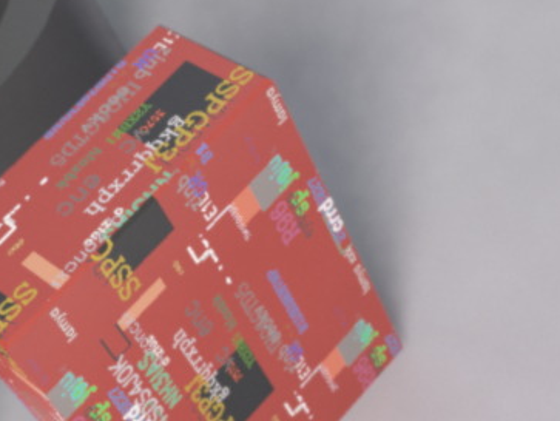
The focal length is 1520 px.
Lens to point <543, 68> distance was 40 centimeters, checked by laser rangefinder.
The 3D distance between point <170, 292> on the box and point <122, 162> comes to 2.7 centimeters.
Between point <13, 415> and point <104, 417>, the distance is 9.9 centimeters.
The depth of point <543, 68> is 40 centimeters.
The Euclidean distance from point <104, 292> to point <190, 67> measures 4.9 centimeters.
